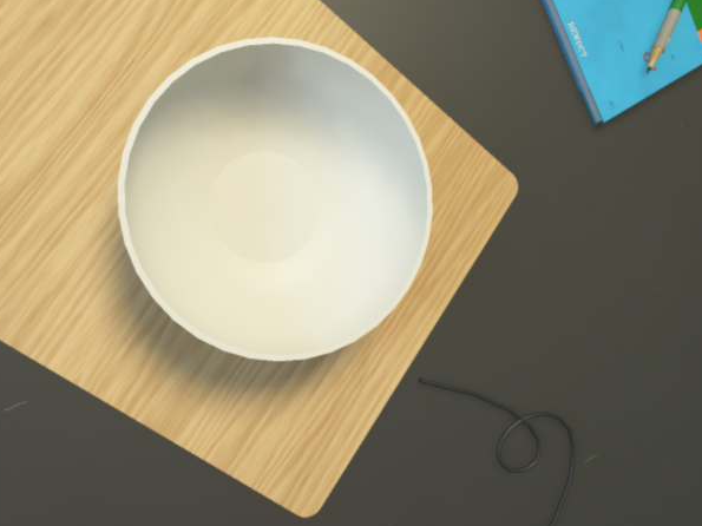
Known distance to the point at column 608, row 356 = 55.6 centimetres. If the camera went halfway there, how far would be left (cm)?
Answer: 27.8 cm
